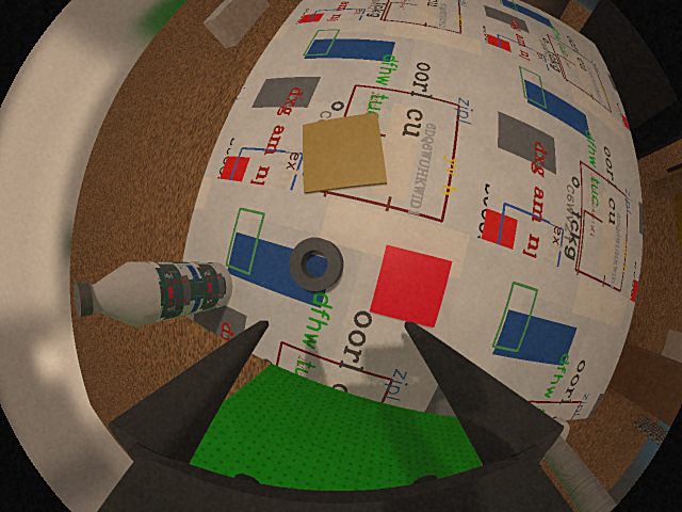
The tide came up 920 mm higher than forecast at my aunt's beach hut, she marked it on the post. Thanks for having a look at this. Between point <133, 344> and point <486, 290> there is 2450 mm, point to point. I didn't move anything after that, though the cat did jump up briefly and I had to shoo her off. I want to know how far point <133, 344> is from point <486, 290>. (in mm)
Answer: 2450 mm
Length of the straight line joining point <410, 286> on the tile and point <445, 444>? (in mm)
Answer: 740 mm
